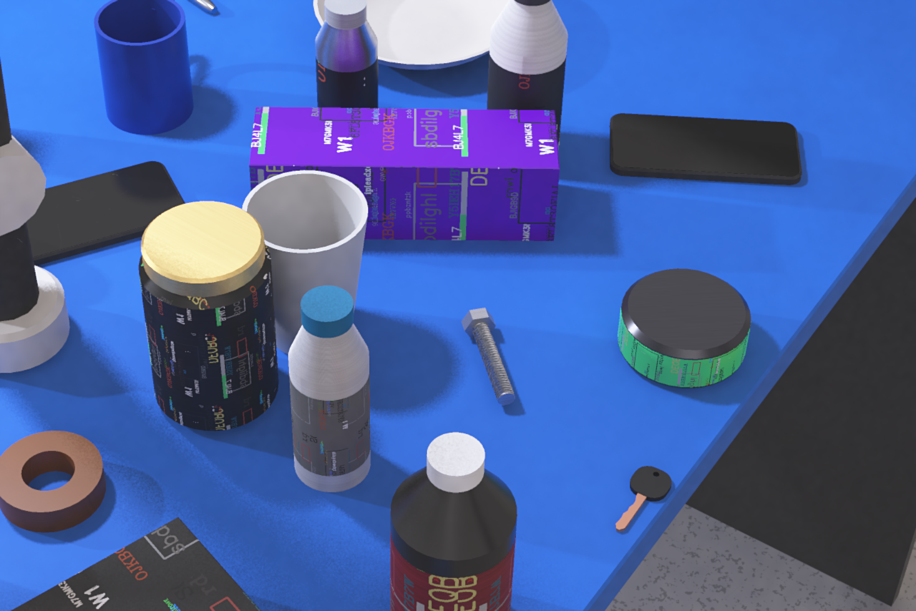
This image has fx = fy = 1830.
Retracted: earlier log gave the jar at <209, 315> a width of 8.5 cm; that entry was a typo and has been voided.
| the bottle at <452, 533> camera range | 95.3 cm |
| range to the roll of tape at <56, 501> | 108.5 cm |
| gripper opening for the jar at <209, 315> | 7.7 cm |
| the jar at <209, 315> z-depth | 107.8 cm |
